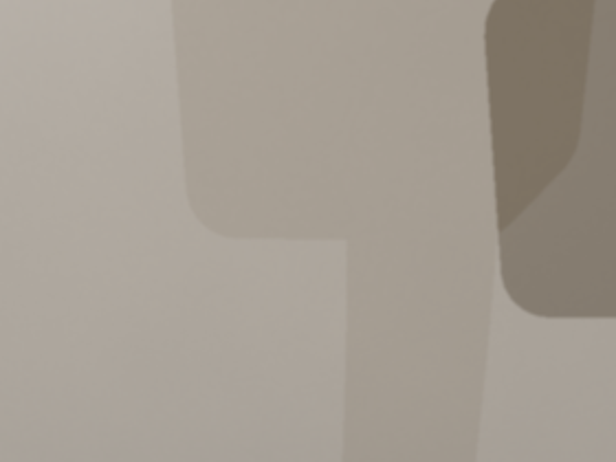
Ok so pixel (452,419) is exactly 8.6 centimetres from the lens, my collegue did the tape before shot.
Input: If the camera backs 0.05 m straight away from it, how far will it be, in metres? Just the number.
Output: 0.136
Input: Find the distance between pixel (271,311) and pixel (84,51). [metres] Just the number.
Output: 0.031
